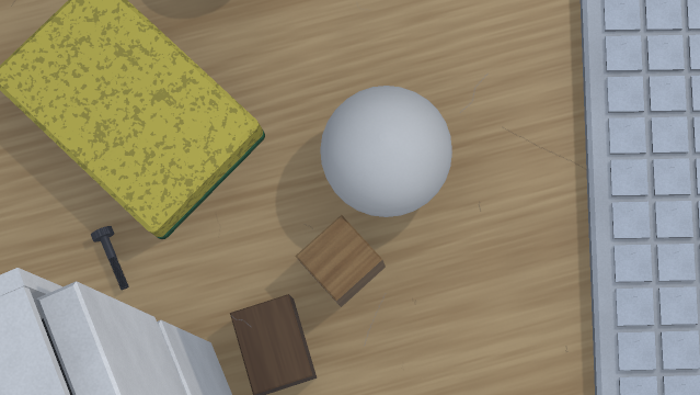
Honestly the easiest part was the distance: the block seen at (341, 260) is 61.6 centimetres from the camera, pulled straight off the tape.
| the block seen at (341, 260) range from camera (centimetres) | 61.6 |
